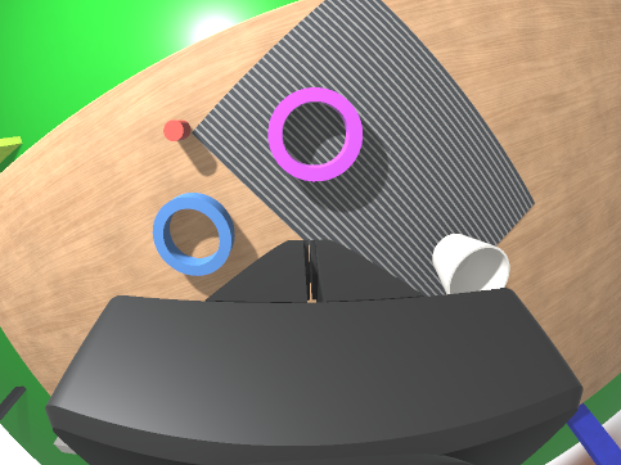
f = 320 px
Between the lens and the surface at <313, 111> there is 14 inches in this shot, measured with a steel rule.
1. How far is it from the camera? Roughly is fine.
That's 14 inches.
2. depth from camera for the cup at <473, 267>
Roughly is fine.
It's 16 inches away.
